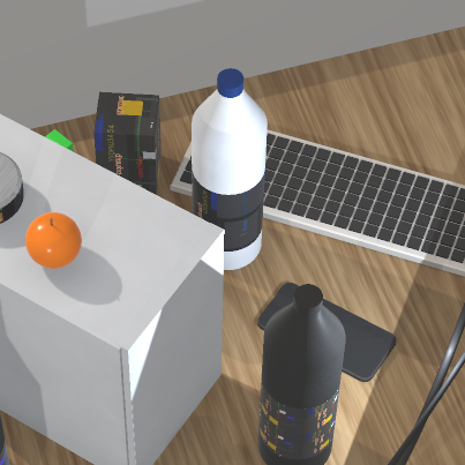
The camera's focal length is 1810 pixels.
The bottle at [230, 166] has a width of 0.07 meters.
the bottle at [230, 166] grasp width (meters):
0.07
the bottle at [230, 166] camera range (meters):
1.72
